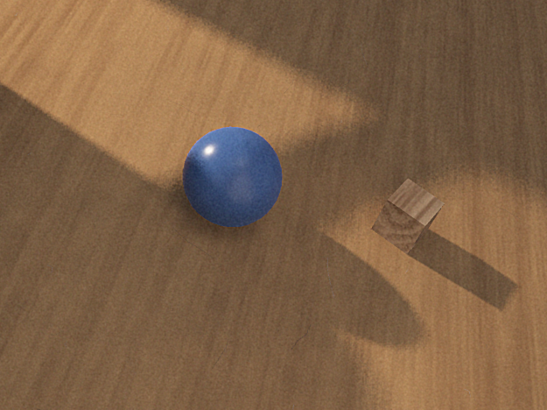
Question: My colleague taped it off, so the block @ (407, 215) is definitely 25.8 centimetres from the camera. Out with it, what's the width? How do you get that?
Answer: Distance from the camera: about 25.8 cm (given)
Endpoints: (386, 201), (426, 229)
Apparent size = sqrt((426 - 386)^2 + (229 - 201)^2) = 49 px
Focal length: about 740 px
Actual size = distance from the camera * apparent size / focal length = 25.8 * 49 / 740 = 1.7 cm
